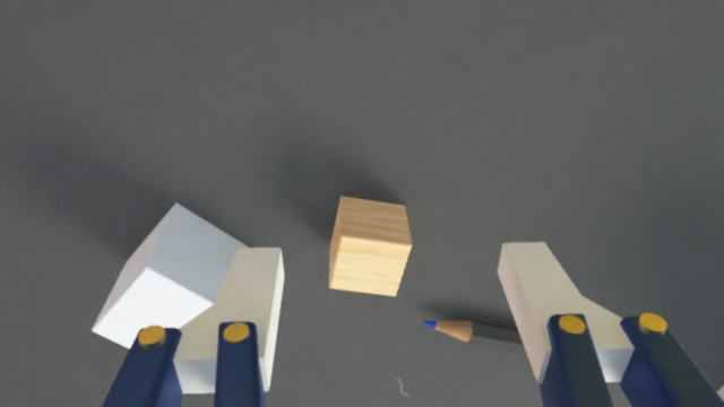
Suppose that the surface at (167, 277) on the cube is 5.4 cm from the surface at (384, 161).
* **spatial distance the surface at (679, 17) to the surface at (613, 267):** 6.7 cm
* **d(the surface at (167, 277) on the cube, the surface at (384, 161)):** 5.4 cm
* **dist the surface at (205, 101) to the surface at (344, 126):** 3.1 cm
